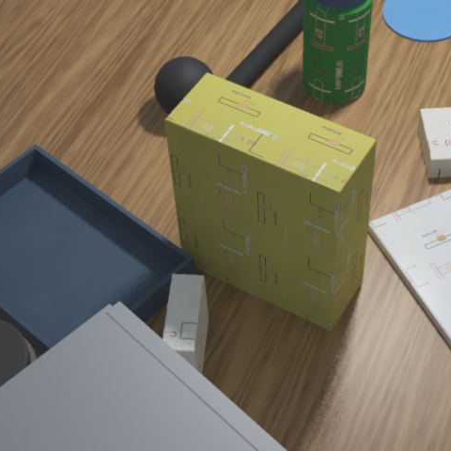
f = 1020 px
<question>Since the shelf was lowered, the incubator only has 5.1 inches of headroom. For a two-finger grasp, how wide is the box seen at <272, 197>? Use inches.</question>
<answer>7.4</answer>
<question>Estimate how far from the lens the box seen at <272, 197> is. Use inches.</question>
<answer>33</answer>
